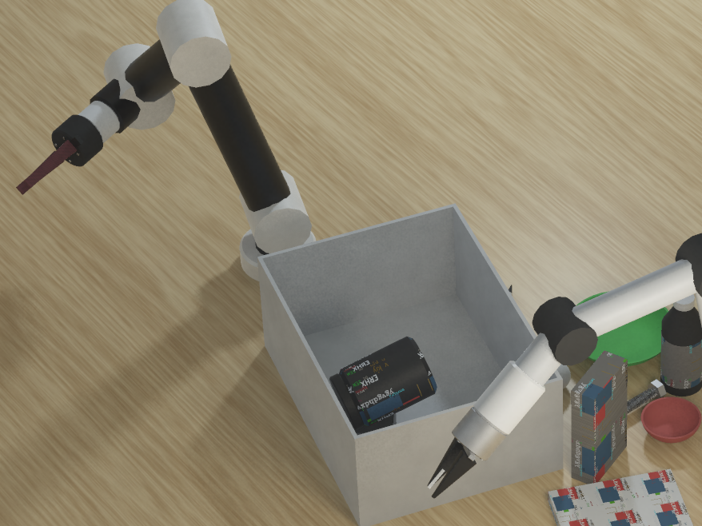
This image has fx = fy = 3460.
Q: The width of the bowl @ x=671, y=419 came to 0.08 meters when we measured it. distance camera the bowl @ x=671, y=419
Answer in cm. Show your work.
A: Physical size = 8.0 cm (your figure)
Edge pixels: (641, 419), (700, 419)
Size in the image = 700 − 641 = 59 px
Depth = focal length × physical size / size in the image = 3460 × 8.0 / 59 = 469.2 cm
